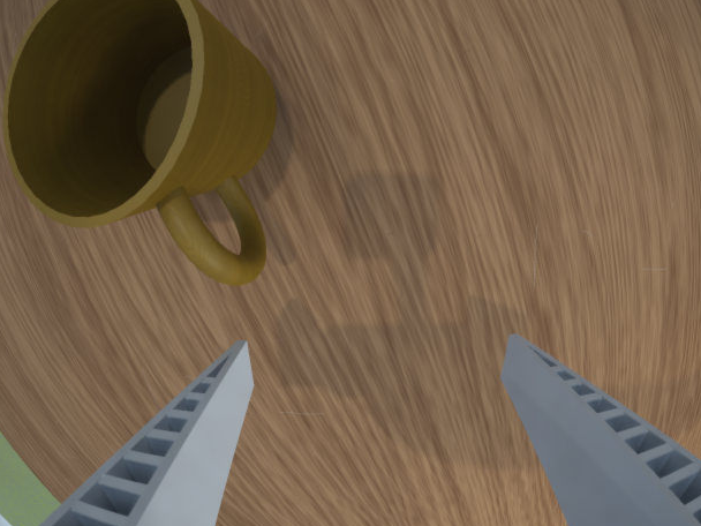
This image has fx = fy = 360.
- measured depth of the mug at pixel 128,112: 14 cm
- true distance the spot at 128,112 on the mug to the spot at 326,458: 23 cm
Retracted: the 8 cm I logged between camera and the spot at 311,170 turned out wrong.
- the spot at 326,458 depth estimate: 21 cm
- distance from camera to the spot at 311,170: 16 cm
